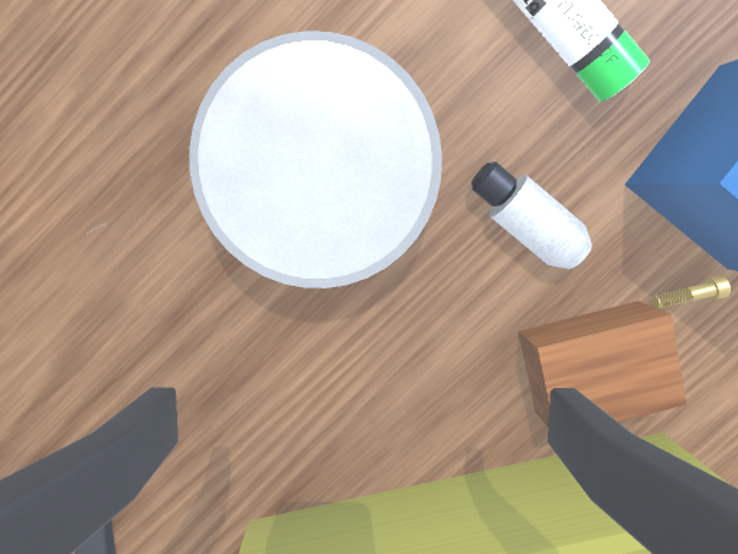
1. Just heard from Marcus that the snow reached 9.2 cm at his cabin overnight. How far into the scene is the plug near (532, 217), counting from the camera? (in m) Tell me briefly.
The plug near (532, 217) sits about 0.201 meters away.
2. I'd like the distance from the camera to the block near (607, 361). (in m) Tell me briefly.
Maybe 0.207 meters.
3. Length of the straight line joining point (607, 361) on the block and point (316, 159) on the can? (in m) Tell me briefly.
Around 0.131 meters.
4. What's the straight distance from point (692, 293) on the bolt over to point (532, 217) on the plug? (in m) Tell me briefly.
Around 0.079 meters.
